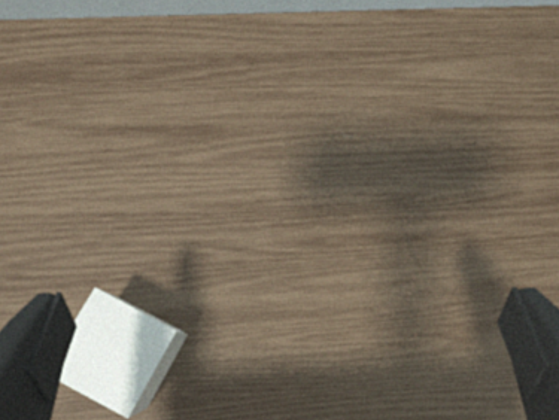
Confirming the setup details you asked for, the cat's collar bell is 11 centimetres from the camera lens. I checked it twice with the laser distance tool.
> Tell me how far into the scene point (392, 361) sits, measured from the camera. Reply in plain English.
Close to 20.8 centimetres.
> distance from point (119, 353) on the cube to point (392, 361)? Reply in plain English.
~10.7 centimetres
